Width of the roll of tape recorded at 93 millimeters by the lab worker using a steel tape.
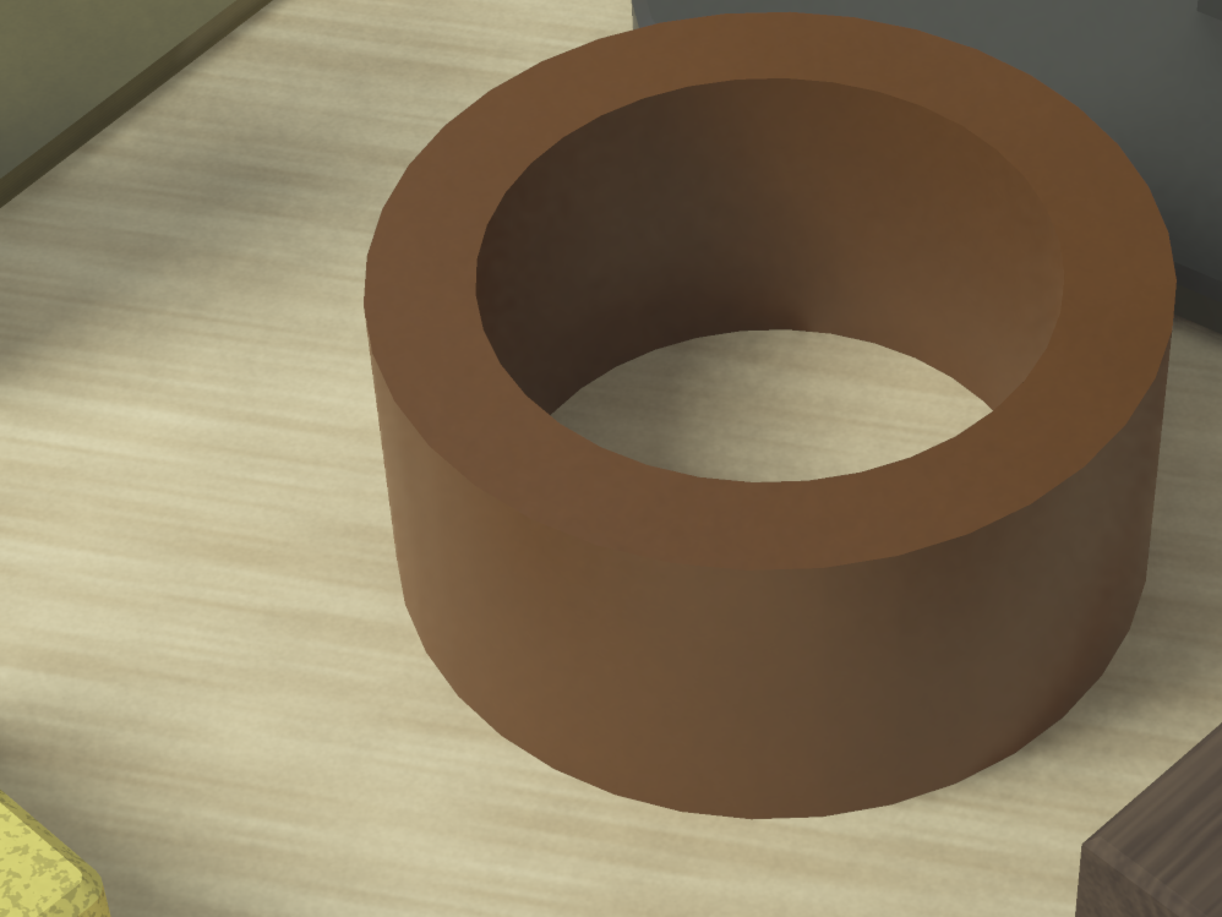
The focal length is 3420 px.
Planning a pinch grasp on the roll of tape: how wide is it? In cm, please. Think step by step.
Actual span ≈ 9.3 cm (given)
So the width is 9.3 cm.
